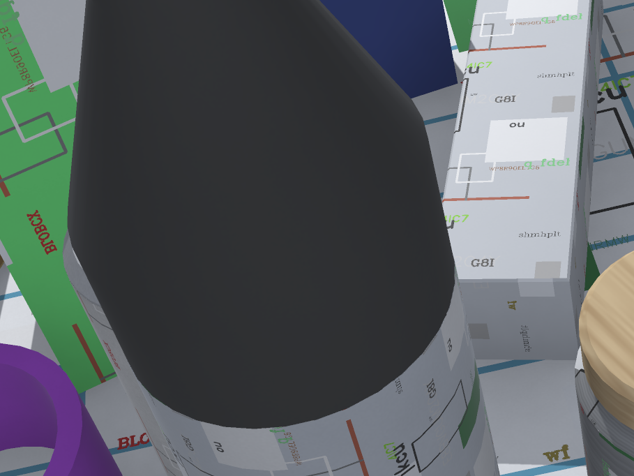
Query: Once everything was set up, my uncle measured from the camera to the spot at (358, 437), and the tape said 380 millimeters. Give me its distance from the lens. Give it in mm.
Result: 380 mm
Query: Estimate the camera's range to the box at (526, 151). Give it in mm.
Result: 646 mm
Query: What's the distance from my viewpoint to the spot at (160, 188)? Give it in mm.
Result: 330 mm
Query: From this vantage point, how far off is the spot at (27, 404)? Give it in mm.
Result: 628 mm
